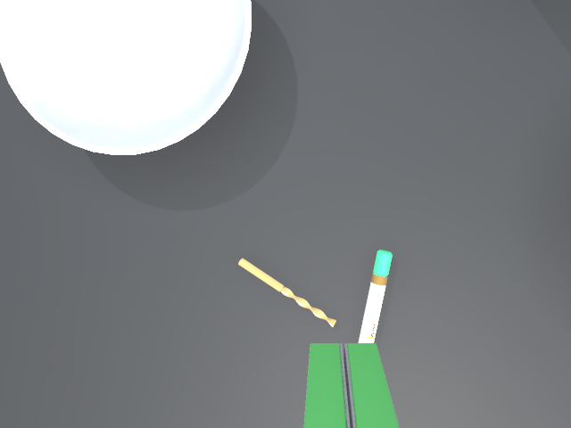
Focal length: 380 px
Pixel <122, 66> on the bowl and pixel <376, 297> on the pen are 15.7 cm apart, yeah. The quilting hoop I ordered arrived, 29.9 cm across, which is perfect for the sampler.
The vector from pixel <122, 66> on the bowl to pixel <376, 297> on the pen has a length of 15.7 cm.
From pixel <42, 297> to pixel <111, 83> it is 11 cm.
